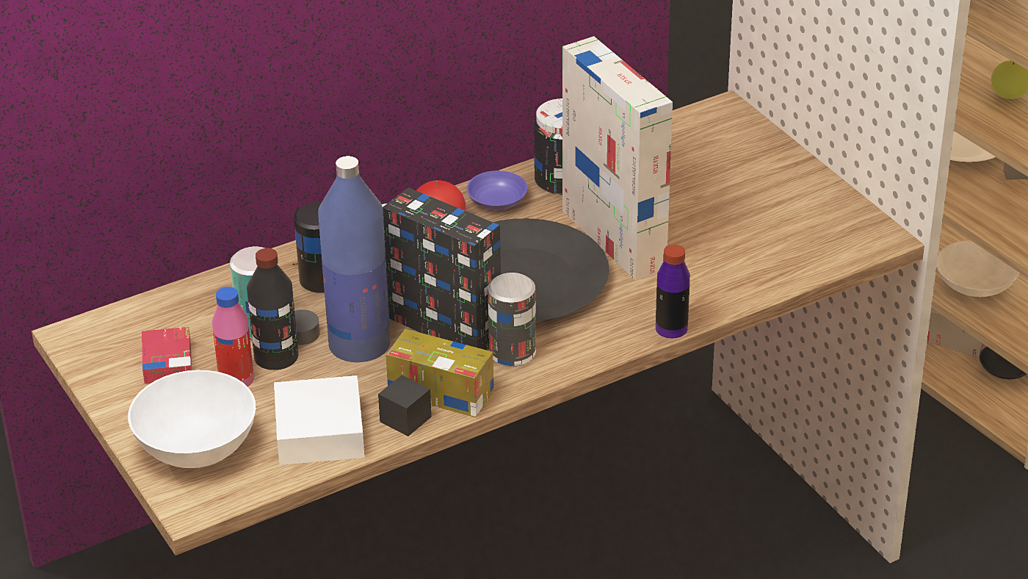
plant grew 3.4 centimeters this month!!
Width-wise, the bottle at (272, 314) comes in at 6 centimeters.
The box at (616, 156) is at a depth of 327 centimeters.
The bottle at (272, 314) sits 313 centimeters from the camera.
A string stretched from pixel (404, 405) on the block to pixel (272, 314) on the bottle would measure 24 centimeters.
